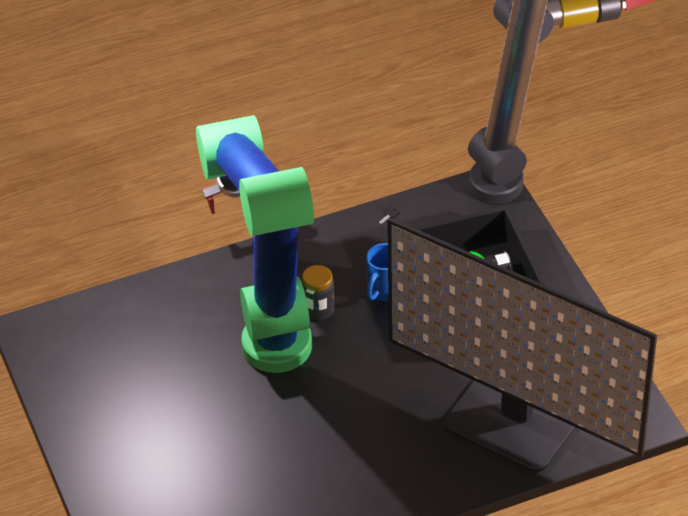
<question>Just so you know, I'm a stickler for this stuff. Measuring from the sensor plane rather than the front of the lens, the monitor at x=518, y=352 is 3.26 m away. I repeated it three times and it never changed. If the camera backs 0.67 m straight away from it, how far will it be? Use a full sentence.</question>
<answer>Going by the figure you gave, it's 3.93 m.</answer>
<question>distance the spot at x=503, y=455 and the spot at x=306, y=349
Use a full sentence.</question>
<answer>The 3D distance between the spot at x=503, y=455 and the spot at x=306, y=349 comes to 0.33 m.</answer>
